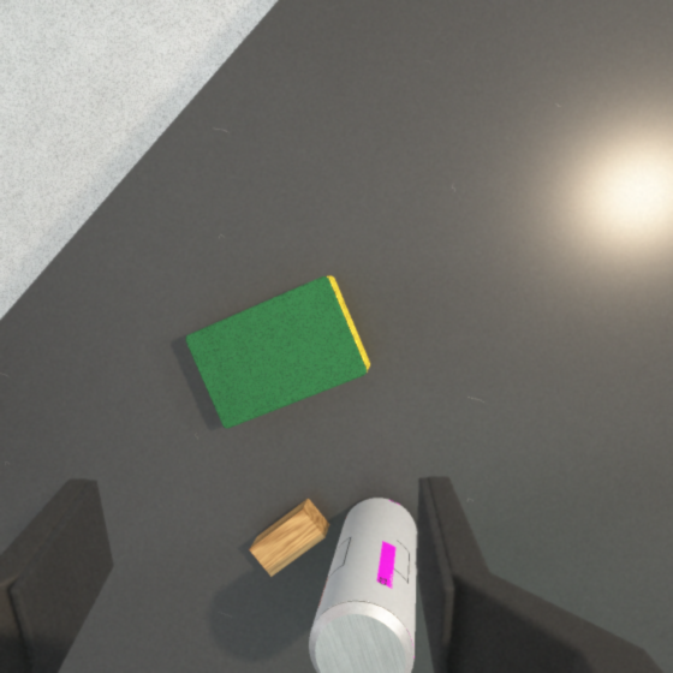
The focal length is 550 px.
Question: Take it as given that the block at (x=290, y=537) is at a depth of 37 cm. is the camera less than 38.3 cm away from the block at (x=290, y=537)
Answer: Yes.

